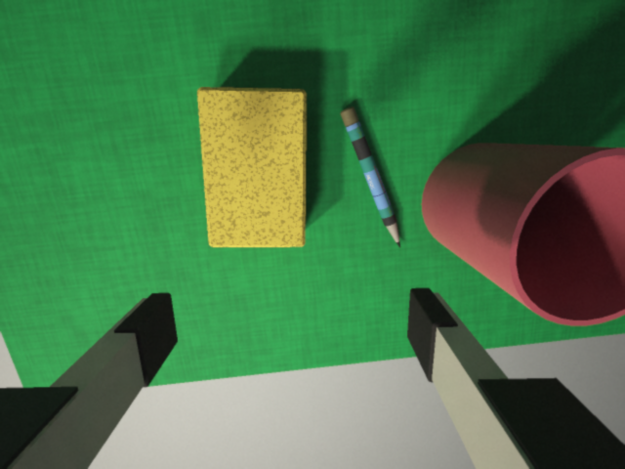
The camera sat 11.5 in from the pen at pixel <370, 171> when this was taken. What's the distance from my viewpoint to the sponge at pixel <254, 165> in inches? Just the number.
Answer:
10
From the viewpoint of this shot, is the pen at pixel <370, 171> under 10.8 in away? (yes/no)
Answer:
no
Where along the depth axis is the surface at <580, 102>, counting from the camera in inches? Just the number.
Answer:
11.7
